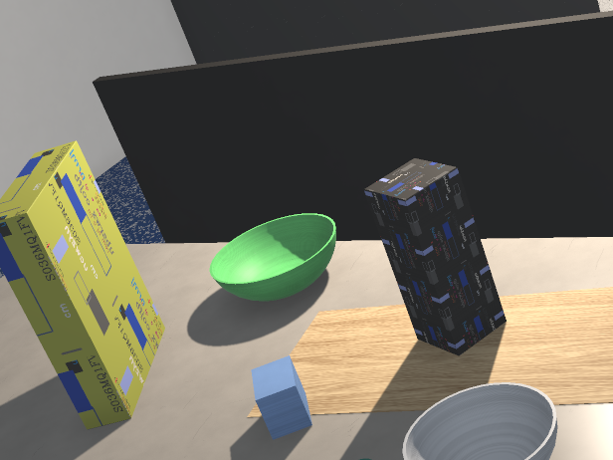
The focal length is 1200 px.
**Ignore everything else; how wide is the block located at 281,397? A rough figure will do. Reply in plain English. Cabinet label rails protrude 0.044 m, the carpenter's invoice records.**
In reality, the block located at 281,397 is 0.05 m wide.

